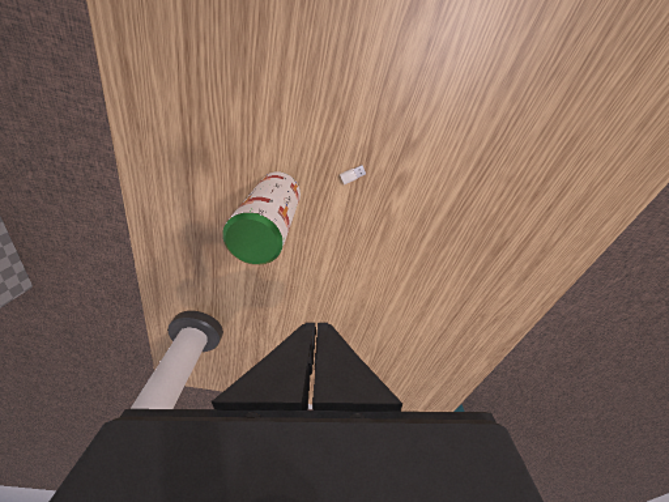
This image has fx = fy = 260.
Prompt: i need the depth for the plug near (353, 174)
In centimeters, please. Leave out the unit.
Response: 32.1

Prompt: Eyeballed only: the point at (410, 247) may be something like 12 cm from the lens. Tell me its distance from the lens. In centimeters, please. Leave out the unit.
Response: 38.6

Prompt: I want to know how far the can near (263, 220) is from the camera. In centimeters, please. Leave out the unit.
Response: 21.9

